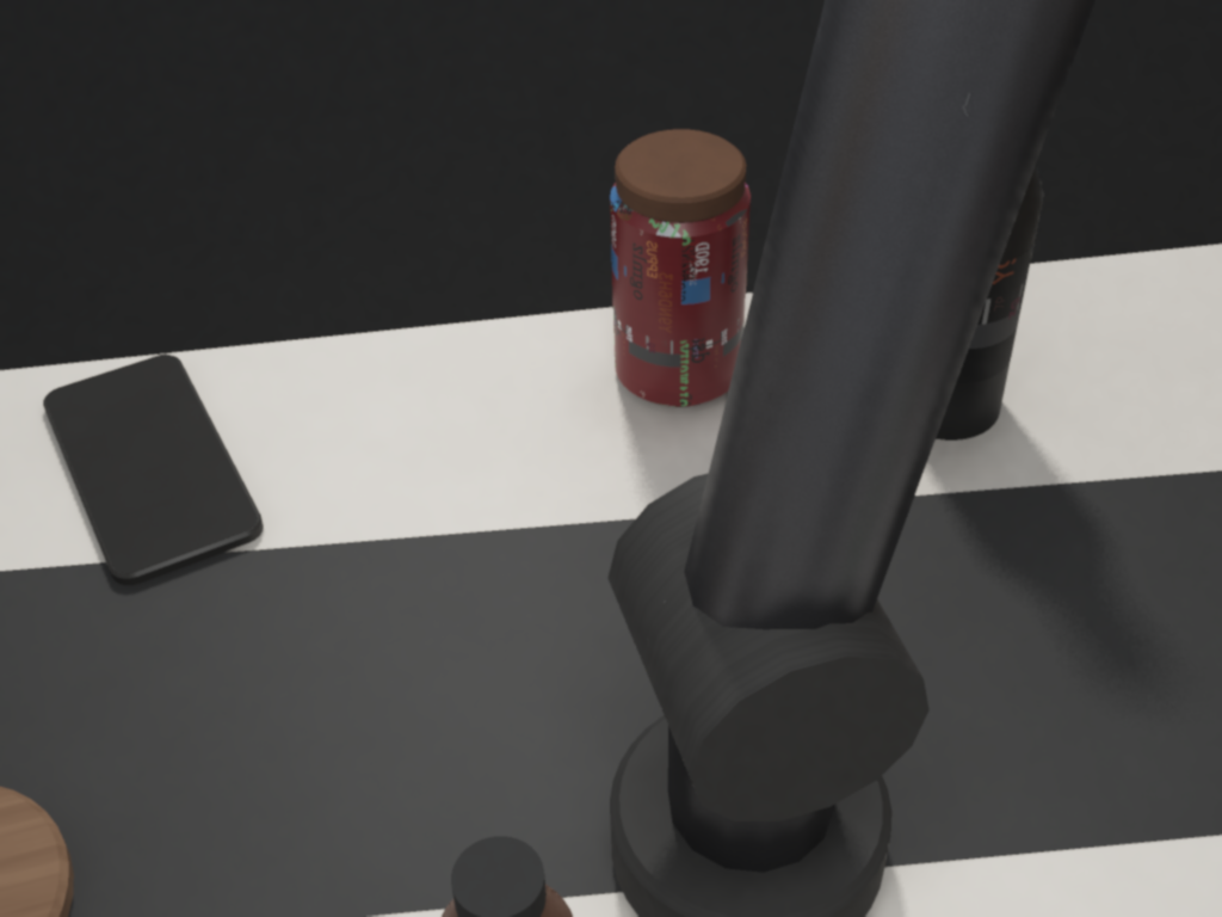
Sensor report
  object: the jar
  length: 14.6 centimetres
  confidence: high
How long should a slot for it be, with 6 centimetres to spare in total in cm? 20.6
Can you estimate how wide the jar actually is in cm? 6.8
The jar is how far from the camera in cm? 78.1
